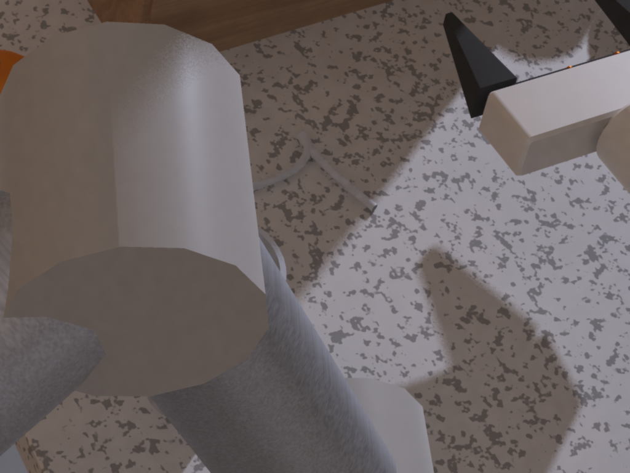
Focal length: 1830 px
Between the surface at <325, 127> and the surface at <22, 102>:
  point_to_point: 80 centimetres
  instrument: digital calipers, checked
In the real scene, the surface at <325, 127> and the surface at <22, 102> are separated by 80 centimetres, point to point.
